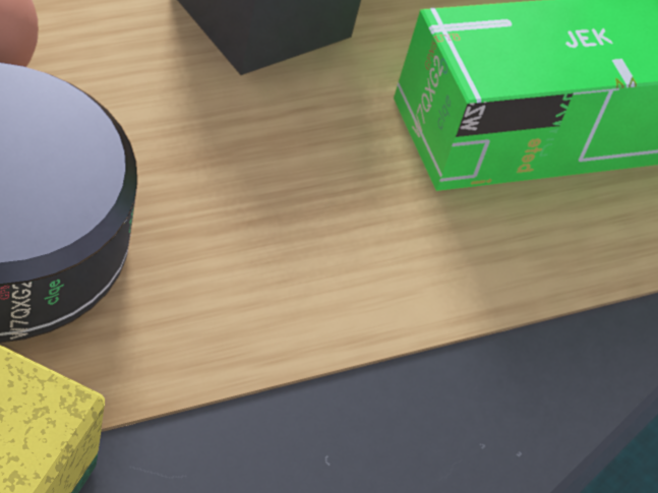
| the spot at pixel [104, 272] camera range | 17 in. |
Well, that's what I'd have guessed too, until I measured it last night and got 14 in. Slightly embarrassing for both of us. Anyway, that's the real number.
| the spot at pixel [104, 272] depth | 14 in. |
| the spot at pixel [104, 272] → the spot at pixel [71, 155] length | 1 in. |
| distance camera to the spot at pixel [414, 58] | 16 in. |
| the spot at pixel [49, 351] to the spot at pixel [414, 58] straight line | 5 in. |
